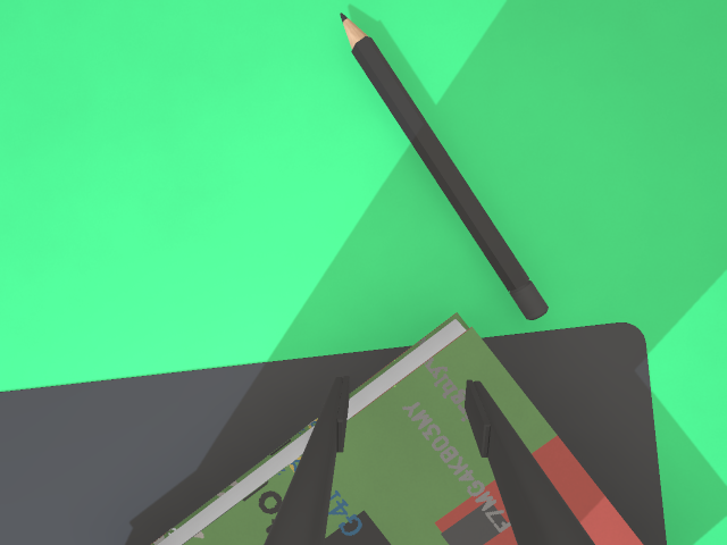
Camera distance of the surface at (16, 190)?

183 mm

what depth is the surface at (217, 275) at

179 mm

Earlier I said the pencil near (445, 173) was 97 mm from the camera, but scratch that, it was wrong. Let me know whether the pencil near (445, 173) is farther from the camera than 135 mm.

yes

